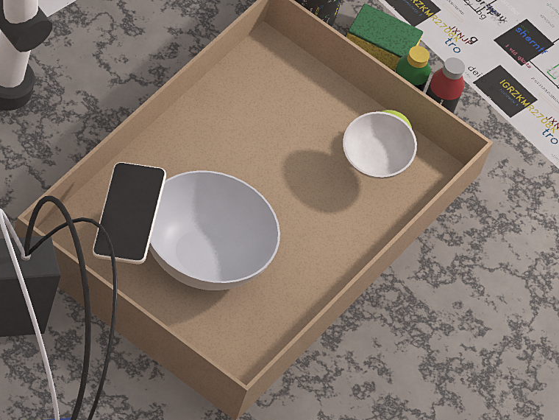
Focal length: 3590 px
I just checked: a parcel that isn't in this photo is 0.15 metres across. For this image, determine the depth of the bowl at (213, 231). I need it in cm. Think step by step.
True size: about 17.5 cm
Opposite edges: (156, 217), (277, 247)
Size in pixels = sqrt((277 - 156)^2 + (247 - 217)^2) = 125 px
Depth = focal length * true size / size in pixels = 3590 * 17.5 / 125 = 502.6 cm
